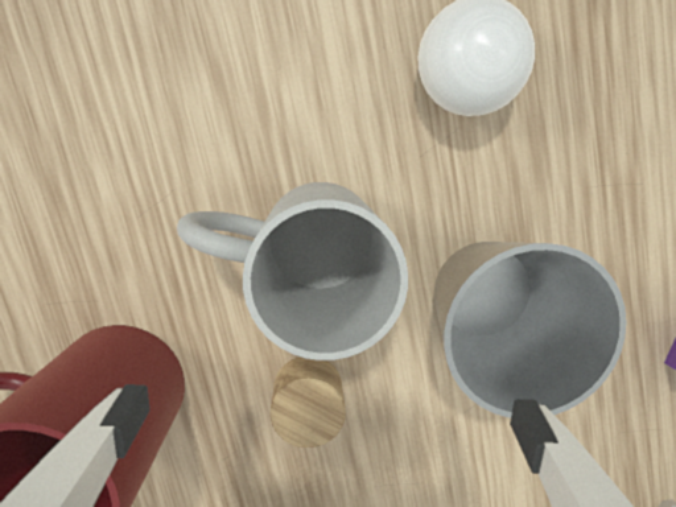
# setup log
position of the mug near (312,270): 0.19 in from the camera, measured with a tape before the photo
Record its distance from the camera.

Roughly 12 in. The 0.19 in figure must have the wrong number or unit.

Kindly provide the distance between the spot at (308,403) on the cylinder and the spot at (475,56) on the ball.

Roughly 7.8 in in a straight line.

